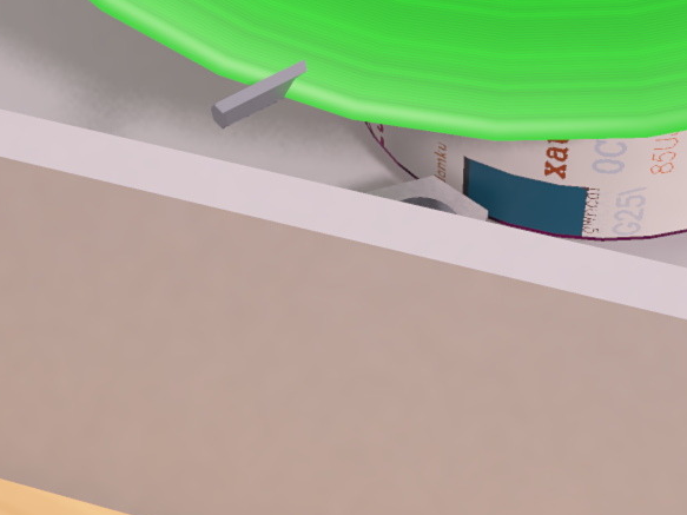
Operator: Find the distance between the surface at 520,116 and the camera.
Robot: About 0.238 m from the camera.
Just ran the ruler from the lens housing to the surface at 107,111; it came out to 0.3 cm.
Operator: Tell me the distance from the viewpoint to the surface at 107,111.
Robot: That 0.3 cm doesn't fit this picture. I'd estimate 0.299 m.
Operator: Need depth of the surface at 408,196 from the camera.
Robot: 0.271 m or so.
